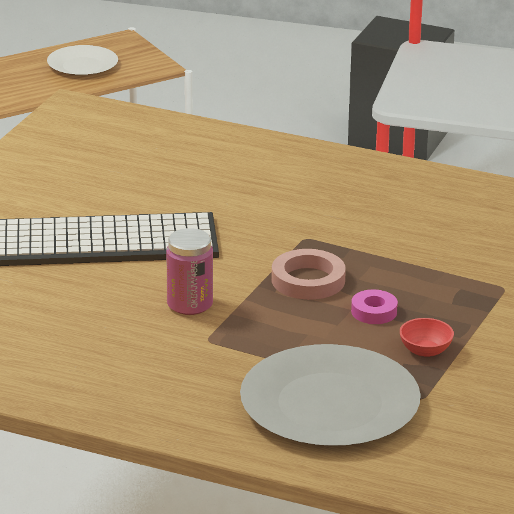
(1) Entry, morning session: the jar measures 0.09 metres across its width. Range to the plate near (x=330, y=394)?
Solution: 3.76 metres
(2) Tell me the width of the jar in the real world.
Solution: 0.09 metres
